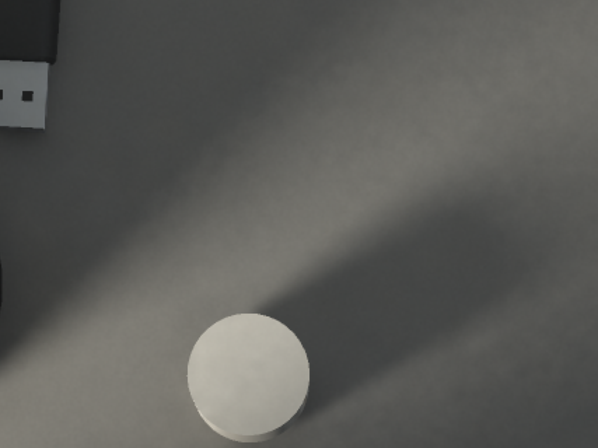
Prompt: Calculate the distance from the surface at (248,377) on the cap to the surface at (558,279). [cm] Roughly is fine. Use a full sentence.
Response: The straight-line distance between the surface at (248,377) on the cap and the surface at (558,279) is 6 cm.

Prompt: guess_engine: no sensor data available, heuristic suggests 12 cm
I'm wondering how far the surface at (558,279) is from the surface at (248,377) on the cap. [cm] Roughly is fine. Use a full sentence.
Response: A string stretched from the surface at (248,377) on the cap to the surface at (558,279) would measure 6 cm.

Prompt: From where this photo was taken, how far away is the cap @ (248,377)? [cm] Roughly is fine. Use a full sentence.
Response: Relative to the camera, the cap @ (248,377) sits at a depth of 66 cm.

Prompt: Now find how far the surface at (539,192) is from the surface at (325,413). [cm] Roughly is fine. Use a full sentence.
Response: Measured point to point, the surface at (325,413) and the surface at (539,192) are 5 cm apart.

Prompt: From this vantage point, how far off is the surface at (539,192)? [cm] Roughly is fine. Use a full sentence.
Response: Relative to the camera, the surface at (539,192) sits at a depth of 69 cm.

